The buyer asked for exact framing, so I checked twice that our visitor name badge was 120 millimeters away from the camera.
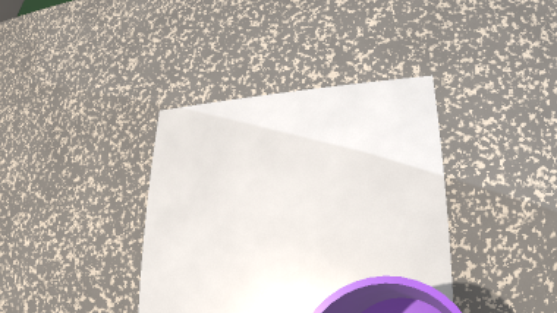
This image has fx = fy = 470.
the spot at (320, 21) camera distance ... 340 millimeters
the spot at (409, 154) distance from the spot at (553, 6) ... 157 millimeters
